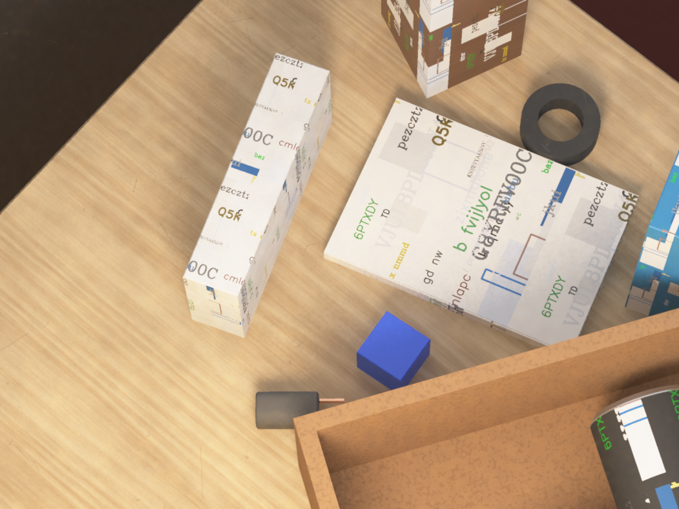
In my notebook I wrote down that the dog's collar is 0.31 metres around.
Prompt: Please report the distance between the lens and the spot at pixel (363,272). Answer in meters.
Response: around 1.77 metres

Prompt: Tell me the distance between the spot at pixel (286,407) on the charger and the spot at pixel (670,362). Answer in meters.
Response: around 0.26 metres

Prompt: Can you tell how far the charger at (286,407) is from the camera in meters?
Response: around 1.72 metres

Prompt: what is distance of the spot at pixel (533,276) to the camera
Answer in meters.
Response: around 1.76 metres

